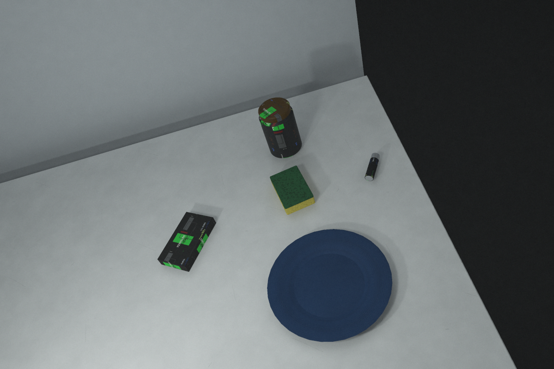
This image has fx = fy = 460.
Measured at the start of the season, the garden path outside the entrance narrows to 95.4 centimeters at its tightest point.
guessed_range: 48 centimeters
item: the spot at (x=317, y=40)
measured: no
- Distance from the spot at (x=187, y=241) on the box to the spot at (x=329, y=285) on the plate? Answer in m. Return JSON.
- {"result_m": 0.308}
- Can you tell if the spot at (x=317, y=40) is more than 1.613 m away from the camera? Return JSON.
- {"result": false}
